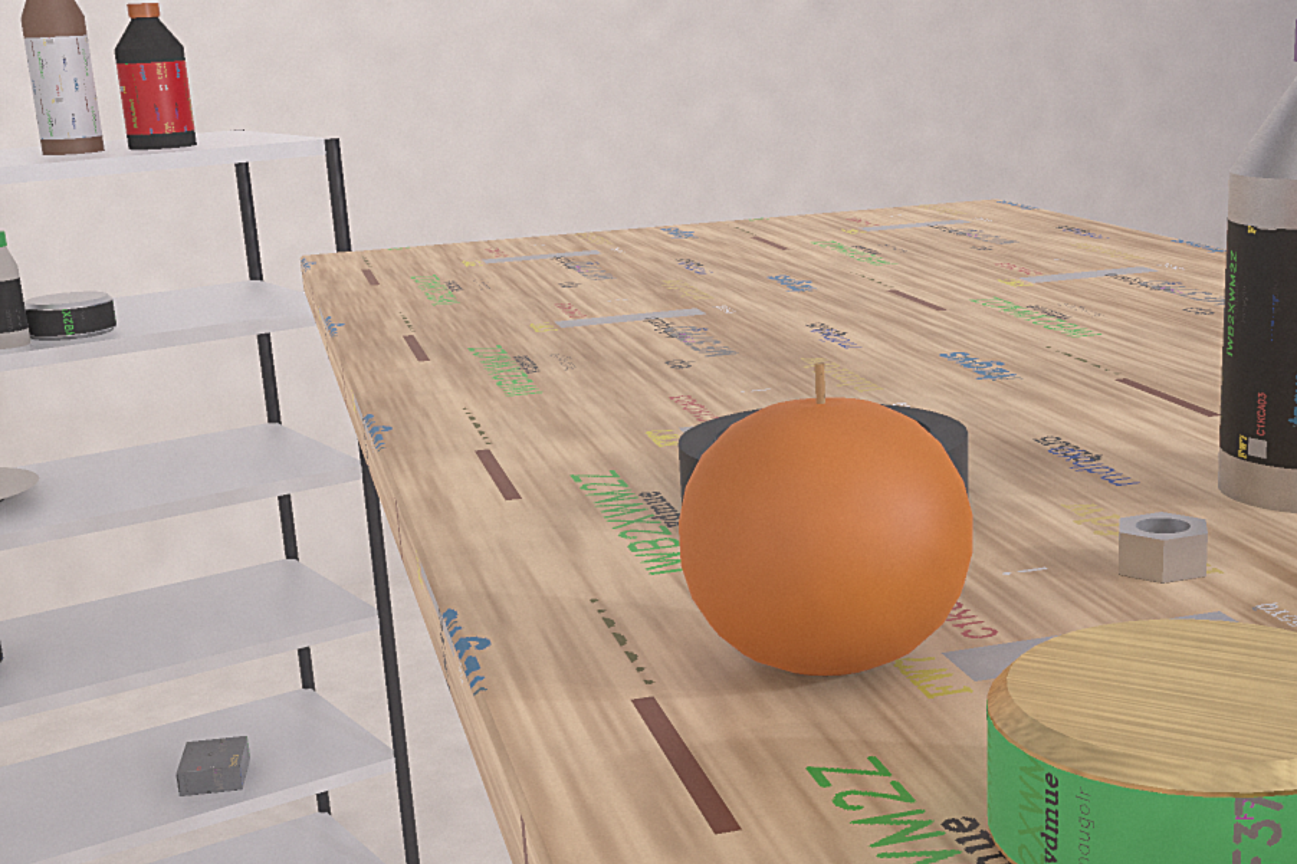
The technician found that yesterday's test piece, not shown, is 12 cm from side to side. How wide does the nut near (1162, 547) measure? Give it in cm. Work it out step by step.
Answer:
Depth ≈ 52.3 cm
Endpoints: (1119, 547), (1207, 547)
Size in the image = 1207 - 1119 = 88 px
Focal length ≈ 1760 px
Real size = depth * size in the image / focal length = 52.3 * 88 / 1760 = 2.6 cm
